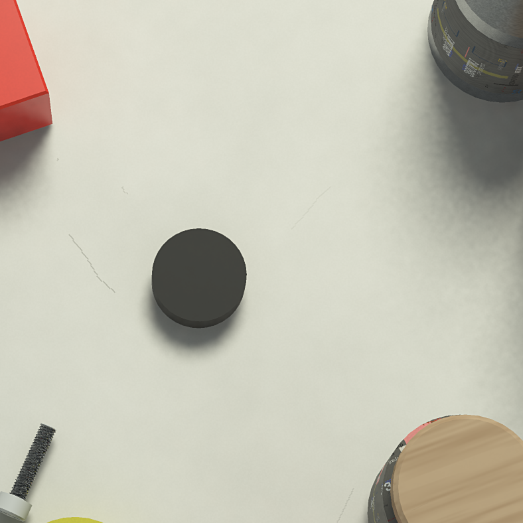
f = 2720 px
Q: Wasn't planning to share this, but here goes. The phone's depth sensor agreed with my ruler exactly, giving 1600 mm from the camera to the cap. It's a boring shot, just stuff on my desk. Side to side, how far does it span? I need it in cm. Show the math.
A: Depth = 160.0 cm (from the question)
Endpoints: (152, 275), (245, 281)
Size in the image = √((245 − 152)² + (281 − 275)²) = 93 px
Real size = depth × size in the image ÷ focal length = 160.0 × 93 ÷ 2720 = 5.5 cm
